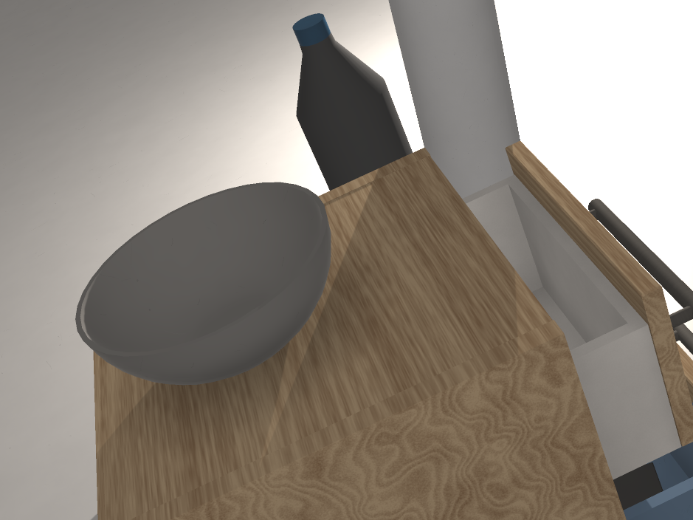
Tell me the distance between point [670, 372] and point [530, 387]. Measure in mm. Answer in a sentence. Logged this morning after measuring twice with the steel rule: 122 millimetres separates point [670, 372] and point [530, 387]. It comes to 122 millimetres.
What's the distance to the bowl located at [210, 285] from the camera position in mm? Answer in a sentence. It's 820 millimetres away.
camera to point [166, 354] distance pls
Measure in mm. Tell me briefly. 664 millimetres from the camera.
